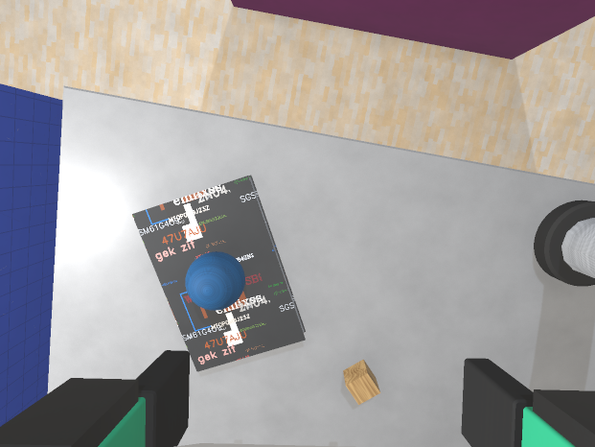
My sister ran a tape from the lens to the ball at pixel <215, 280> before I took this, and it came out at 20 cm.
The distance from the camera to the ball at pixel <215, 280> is 20 cm.
